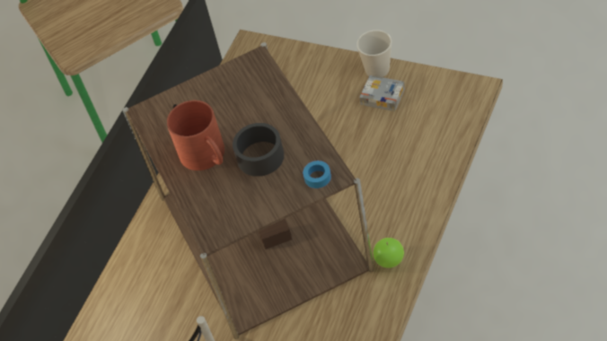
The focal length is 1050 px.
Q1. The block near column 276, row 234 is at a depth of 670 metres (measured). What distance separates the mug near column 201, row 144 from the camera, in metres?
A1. 2 metres

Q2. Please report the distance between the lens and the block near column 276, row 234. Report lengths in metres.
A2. I think there's been a mix-up: it looks like 2.2 metres, not 670 metres.

